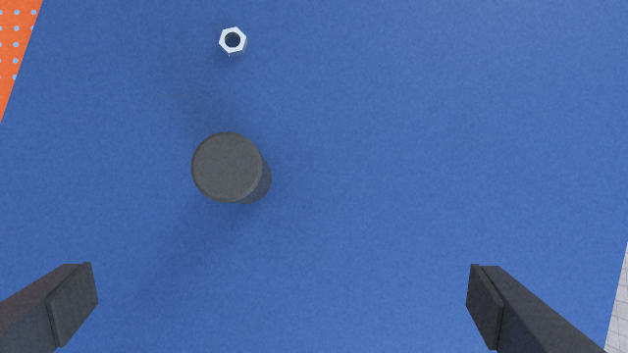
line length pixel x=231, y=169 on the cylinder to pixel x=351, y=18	122 mm
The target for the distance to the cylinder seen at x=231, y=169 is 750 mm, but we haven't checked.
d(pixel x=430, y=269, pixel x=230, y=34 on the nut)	163 mm
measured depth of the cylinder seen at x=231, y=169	166 mm
